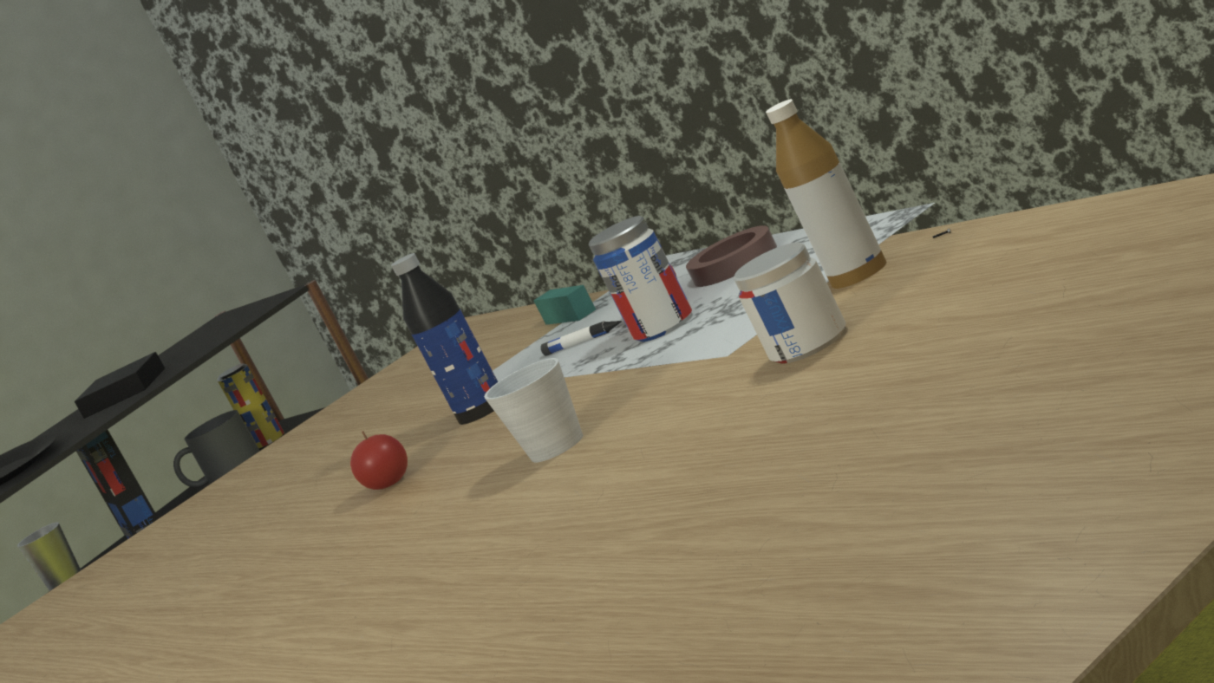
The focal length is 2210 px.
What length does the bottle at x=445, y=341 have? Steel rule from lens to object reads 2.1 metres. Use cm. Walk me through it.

Depth = 210.0 cm (your figure)
Endpoints: (402, 257), (485, 415)
Size in pixels = sqrt((485 - 402)^2 + (415 - 257)^2) = 178 px
Physical size = depth * size in pixels / focal length = 210.0 * 178 / 2210 = 16.9 cm
